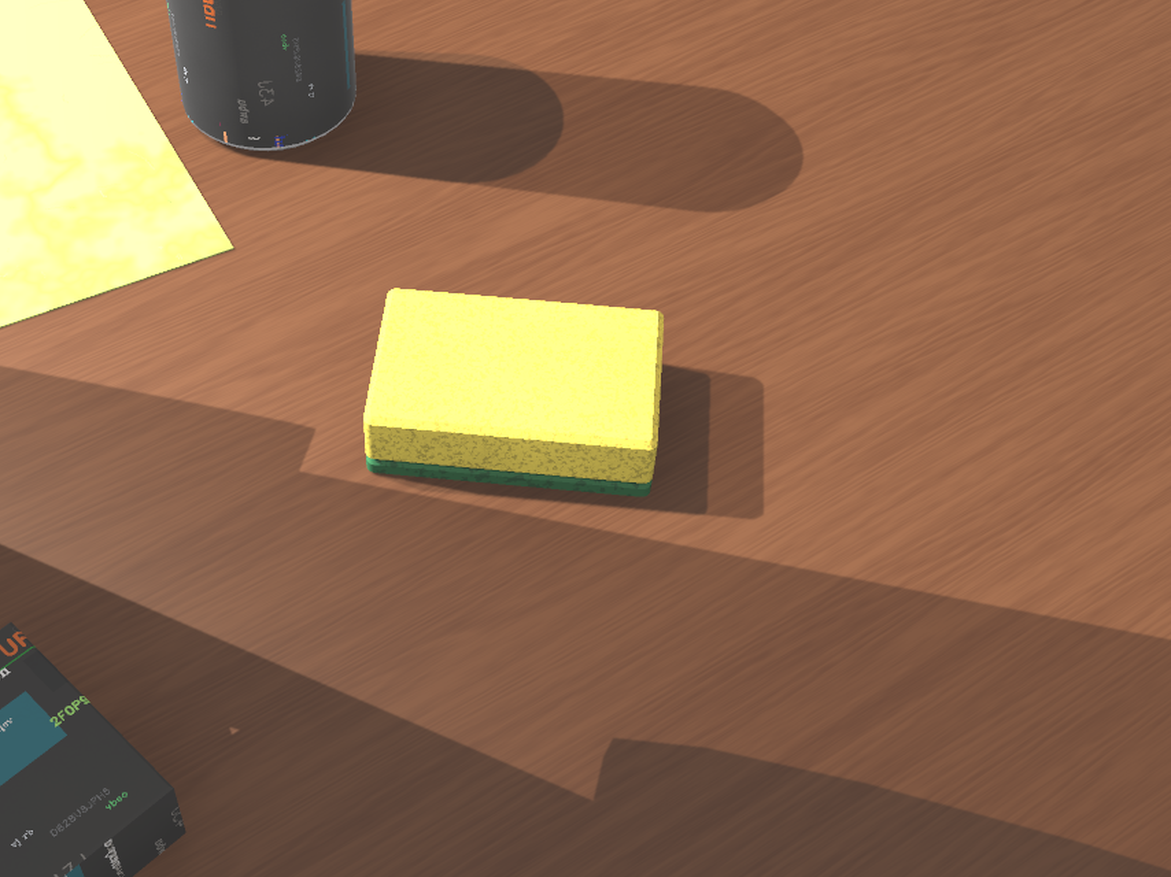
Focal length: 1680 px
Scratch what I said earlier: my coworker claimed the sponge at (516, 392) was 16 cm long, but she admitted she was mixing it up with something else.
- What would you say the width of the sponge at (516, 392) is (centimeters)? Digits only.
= 6.2
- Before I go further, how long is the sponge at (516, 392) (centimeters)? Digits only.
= 8.9
